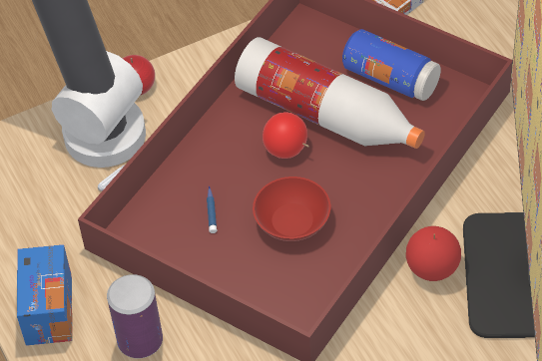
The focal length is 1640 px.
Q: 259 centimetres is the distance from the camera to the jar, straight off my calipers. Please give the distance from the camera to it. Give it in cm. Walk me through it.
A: Distance from the camera ≈ 259.0 cm (your figure)
There's nothing to calculate: the depth is 259.0 cm.
